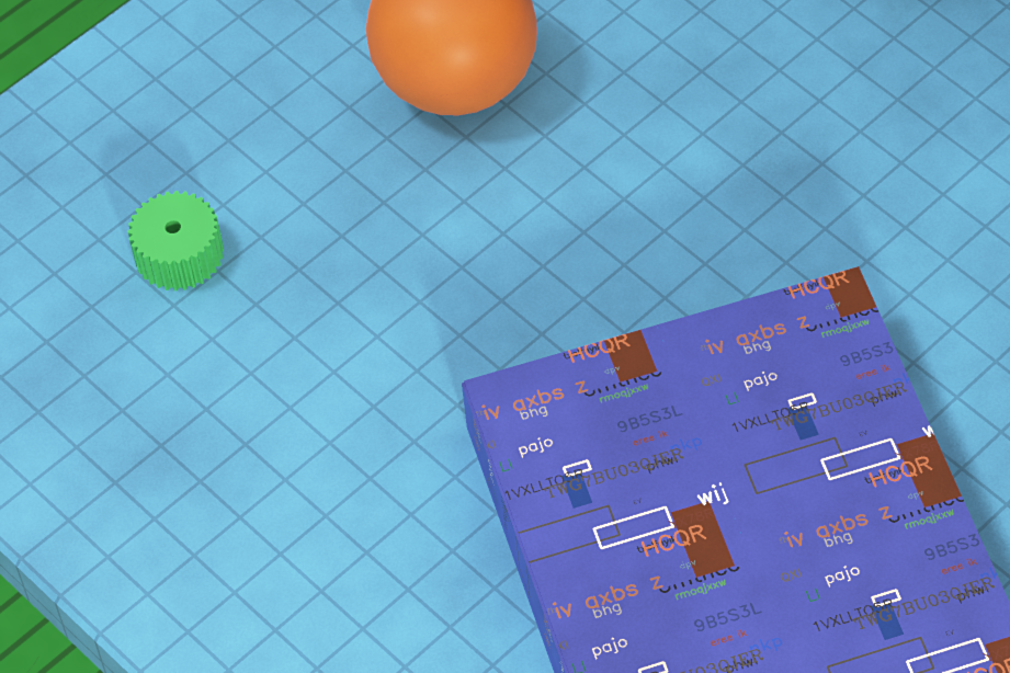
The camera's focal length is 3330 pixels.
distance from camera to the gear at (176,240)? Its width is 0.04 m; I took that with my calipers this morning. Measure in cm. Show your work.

Physical size: about 4.0 cm (your figure)
Edges: (133, 251), (219, 230)
Size in pixels = sqrt((219 - 133)^2 + (251 - 230)^2) = 89 px
Depth = focal length * physical size / size in pixels = 3330 * 4.0 / 89 = 149.7 cm
